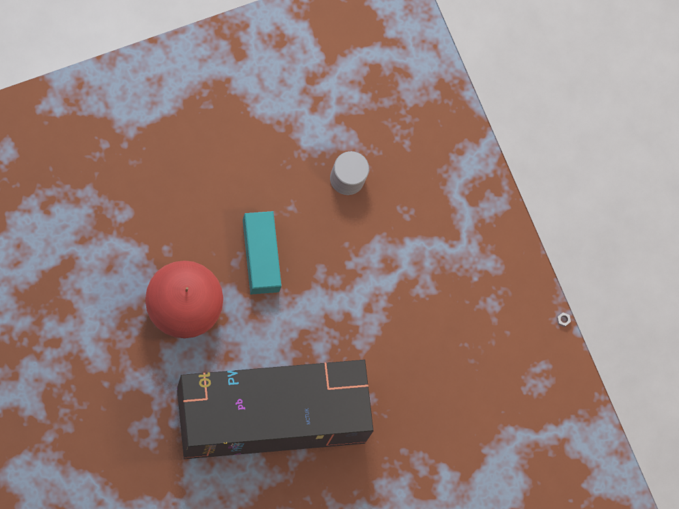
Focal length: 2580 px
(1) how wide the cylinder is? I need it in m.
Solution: 0.04 m
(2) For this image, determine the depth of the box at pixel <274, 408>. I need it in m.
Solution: 2.64 m
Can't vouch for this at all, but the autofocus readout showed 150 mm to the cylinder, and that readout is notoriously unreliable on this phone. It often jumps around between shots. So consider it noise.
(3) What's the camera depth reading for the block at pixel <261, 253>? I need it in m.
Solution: 2.73 m
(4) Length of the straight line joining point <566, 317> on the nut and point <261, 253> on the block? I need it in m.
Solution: 0.34 m
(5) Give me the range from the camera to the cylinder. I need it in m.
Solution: 2.75 m
